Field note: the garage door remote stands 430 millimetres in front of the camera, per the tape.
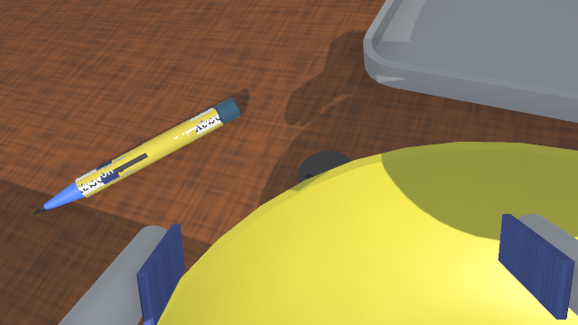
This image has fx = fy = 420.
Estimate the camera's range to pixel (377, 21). 238 millimetres, roughly.
